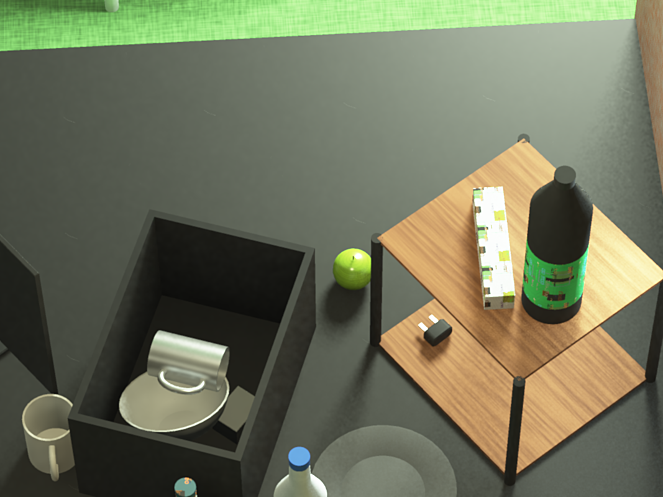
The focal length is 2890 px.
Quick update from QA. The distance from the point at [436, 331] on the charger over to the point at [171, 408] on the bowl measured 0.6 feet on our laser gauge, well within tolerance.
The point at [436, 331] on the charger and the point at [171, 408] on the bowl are 0.6 feet apart.
